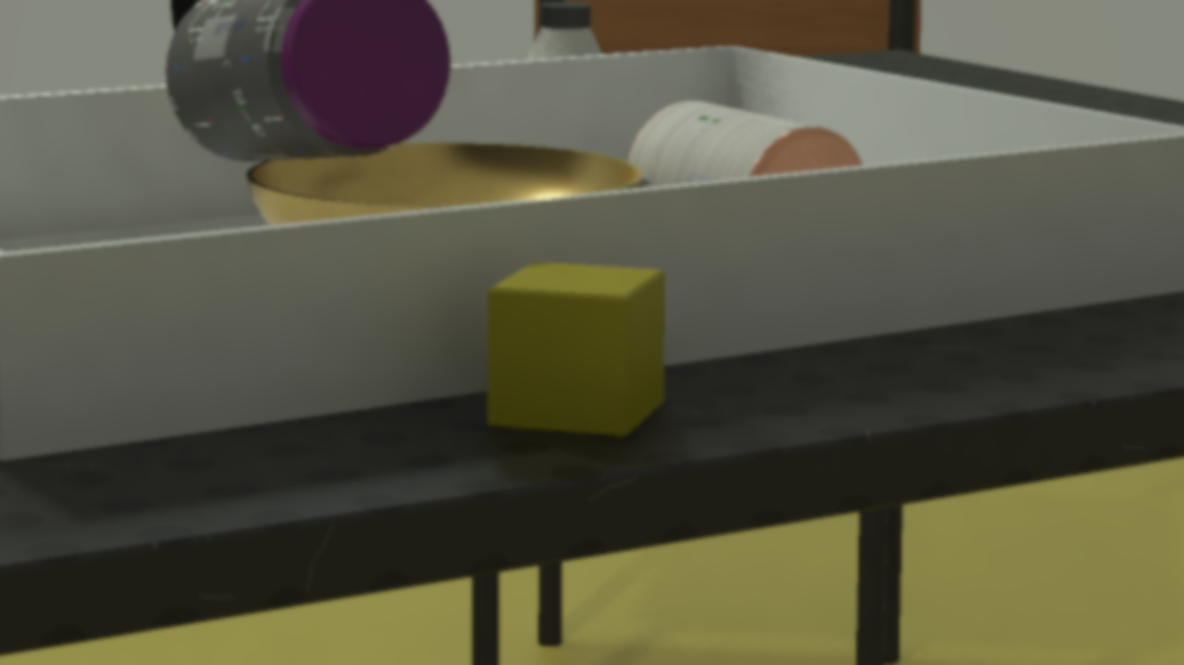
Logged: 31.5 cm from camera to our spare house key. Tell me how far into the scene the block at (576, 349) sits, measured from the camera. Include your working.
True size ≈ 7.0 cm
Opposite edges: (489, 349), (663, 349)
Size in the image = 663 - 489 = 174 px
Focal length ≈ 2790 px
Distance from the camera = focal length × true size / size in the image = 2790 × 7.0 / 174 = 112.2 cm
